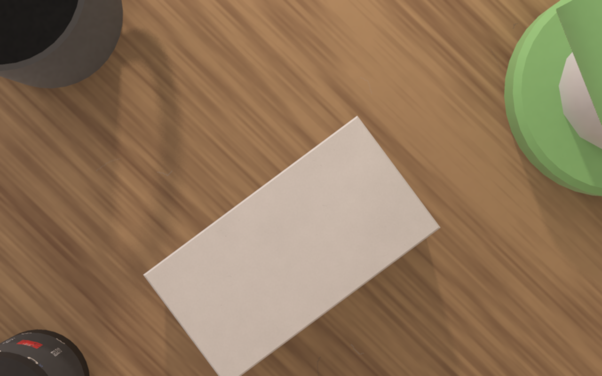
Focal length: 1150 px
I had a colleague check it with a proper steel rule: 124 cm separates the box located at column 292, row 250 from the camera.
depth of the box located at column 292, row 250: 124 cm
